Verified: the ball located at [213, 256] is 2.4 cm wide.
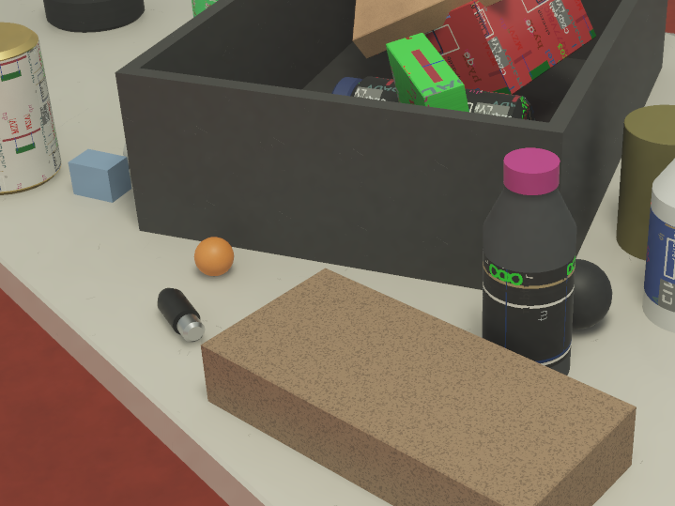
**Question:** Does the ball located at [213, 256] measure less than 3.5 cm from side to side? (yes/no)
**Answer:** yes

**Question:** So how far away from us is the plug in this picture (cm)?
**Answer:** 72.2 cm

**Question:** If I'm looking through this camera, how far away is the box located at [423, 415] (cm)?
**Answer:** 60.3 cm

